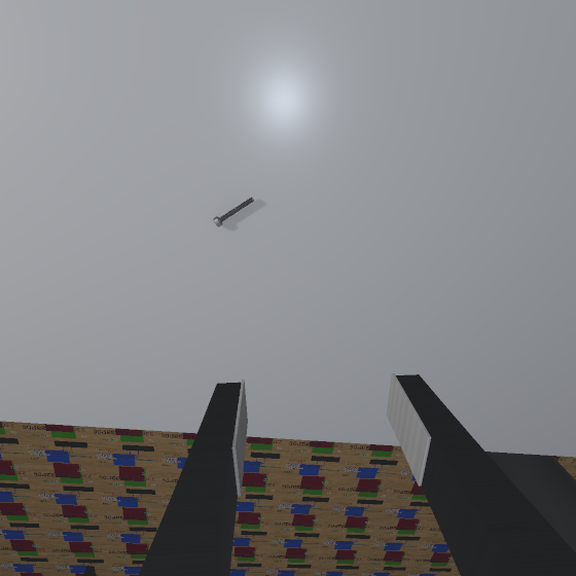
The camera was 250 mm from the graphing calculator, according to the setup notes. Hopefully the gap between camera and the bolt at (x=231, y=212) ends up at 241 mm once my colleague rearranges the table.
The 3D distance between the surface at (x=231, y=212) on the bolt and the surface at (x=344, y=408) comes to 168 mm.
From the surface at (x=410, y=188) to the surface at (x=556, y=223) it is 97 mm.
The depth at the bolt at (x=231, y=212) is 177 mm.
